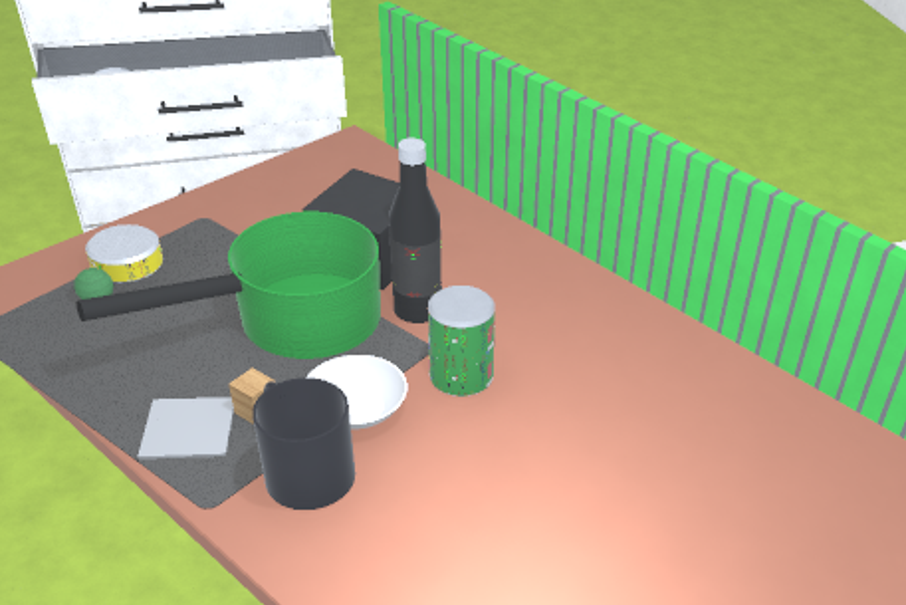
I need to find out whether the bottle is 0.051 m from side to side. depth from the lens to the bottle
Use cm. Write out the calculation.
Real span ≈ 5.7 cm
Edges: (389, 232), (438, 229)
Apparent span = √((438 − 389)² + (232 − 229)²) = 49 px
Focal length ≈ 1020 px
Depth = focal length × real span ÷ apparent span = 1020 × 5.7 ÷ 49 = 118.7 cm
